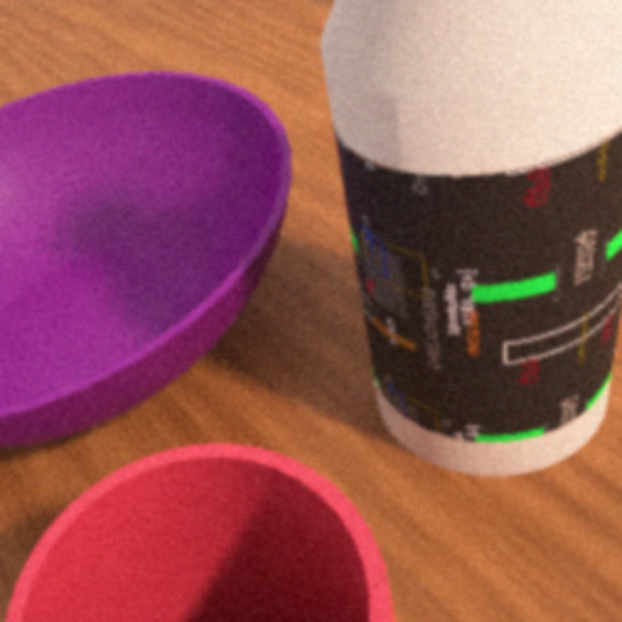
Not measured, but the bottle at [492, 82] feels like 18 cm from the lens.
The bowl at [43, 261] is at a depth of 32.2 cm.
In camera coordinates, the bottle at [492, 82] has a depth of 14.4 cm.
